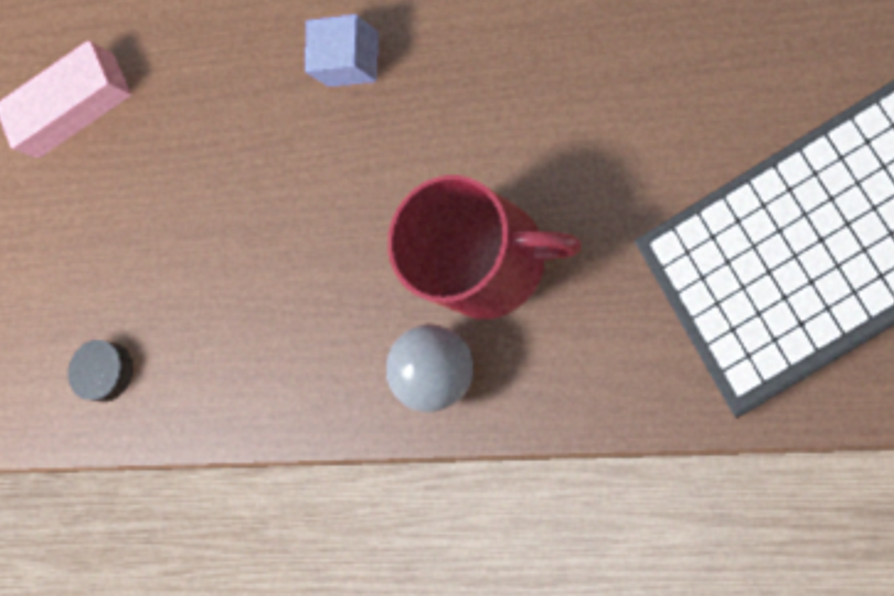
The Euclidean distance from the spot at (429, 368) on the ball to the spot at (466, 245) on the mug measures 0.102 m.
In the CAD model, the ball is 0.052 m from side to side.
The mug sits 0.949 m from the camera.
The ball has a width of 0.052 m.
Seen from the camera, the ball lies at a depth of 0.88 m.
